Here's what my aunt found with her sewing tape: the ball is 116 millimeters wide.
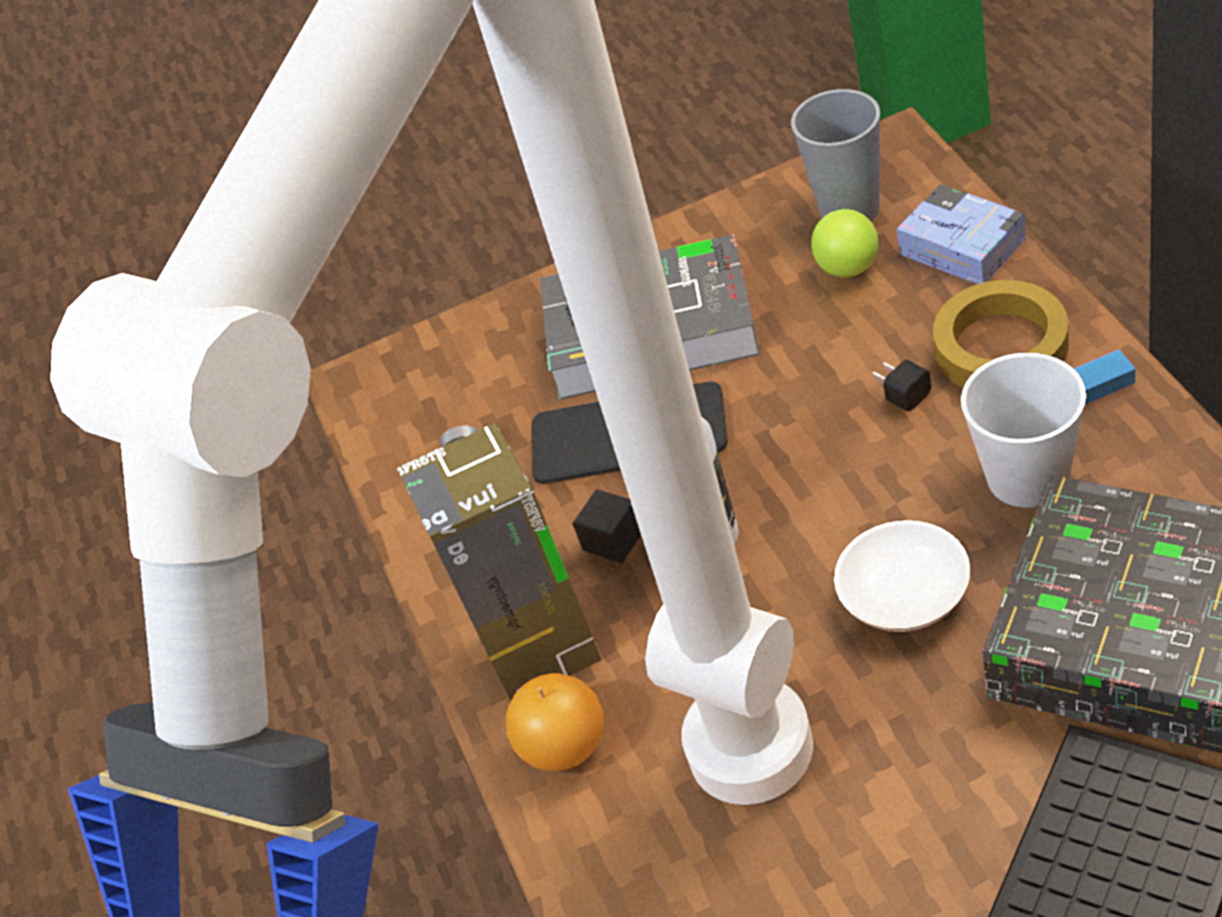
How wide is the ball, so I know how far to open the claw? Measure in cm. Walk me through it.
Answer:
Physical size ≈ 11.6 cm (from the question)
So the width is 11.6 cm.
